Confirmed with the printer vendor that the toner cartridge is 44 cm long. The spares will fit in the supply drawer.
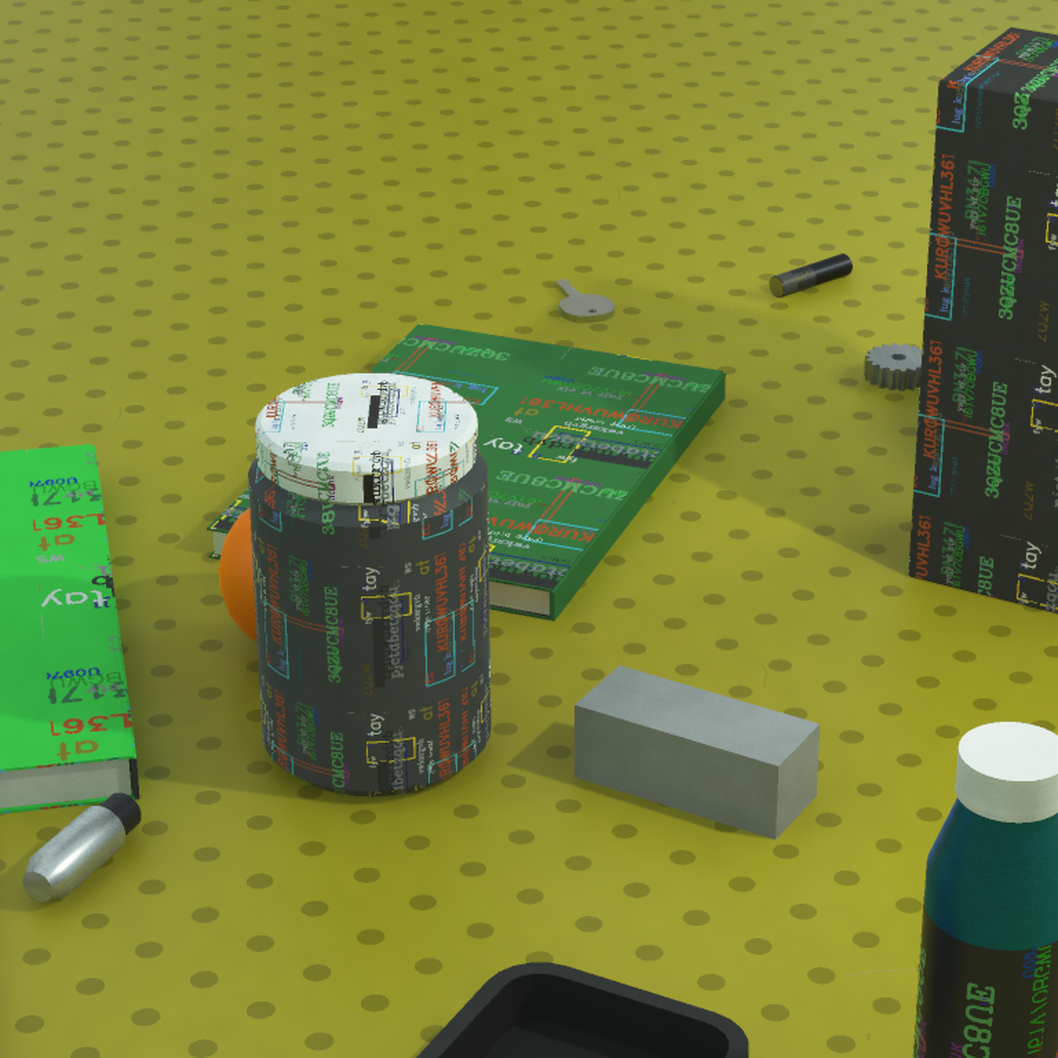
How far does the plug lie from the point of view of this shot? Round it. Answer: 94 cm
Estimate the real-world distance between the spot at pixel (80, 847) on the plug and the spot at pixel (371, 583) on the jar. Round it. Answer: 12 cm
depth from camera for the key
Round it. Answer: 136 cm
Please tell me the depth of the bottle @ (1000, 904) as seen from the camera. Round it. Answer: 79 cm
